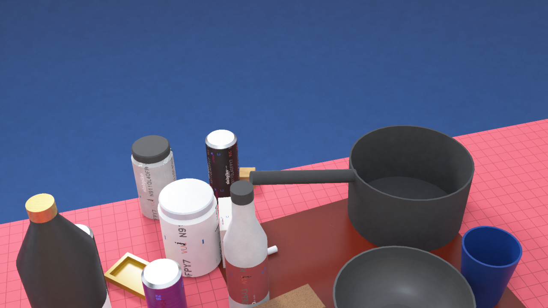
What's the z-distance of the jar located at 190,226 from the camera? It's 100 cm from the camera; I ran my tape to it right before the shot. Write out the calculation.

Distance from the camera = 100.0 cm, as given
Answer: 100.0 cm
